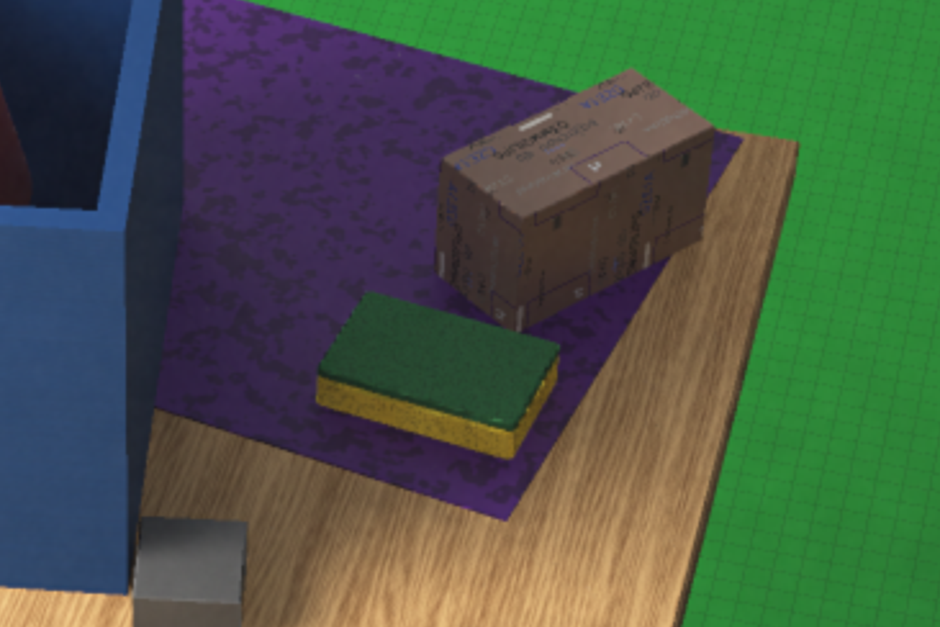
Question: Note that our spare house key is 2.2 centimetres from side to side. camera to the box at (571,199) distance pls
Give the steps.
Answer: True size ≈ 9.6 cm
Opposite edges: (533, 115), (615, 281)
Size in pixels = √((615 - 533)² + (281 - 115)²) = 185 px
Focal length ≈ 3800 px
Depth = focal length · true size / size in pixels = 3800 · 9.6 / 185 = 197.2 cm
